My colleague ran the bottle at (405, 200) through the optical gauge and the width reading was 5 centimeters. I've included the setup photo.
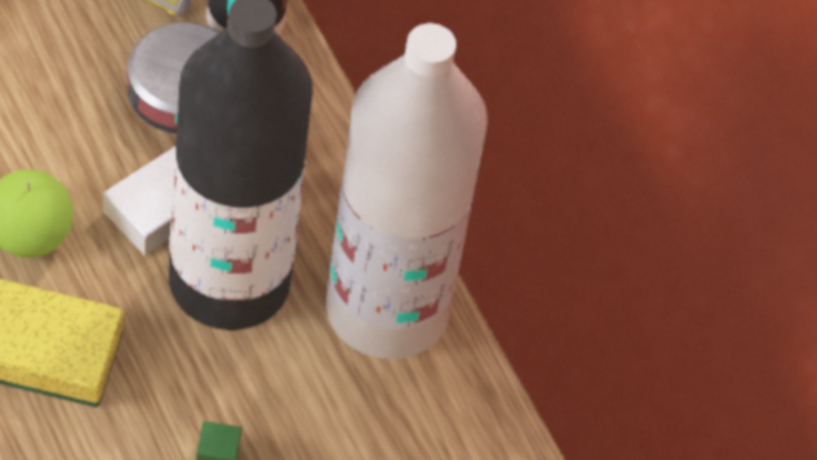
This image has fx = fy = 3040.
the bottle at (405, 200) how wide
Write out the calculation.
Actual span = 5.0 cm (from the question)
No estimate is needed, so the answer is 5.0 cm.
